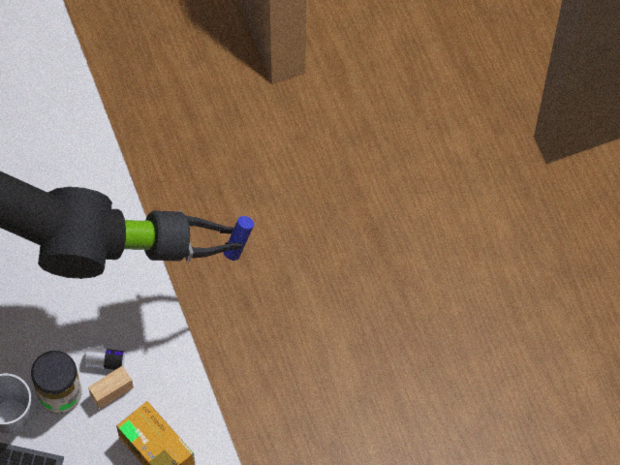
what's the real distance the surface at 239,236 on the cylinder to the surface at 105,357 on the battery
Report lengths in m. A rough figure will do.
0.3m.

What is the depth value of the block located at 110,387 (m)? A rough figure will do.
4.1m.

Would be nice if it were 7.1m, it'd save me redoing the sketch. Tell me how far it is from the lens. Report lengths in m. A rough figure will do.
4.1m.

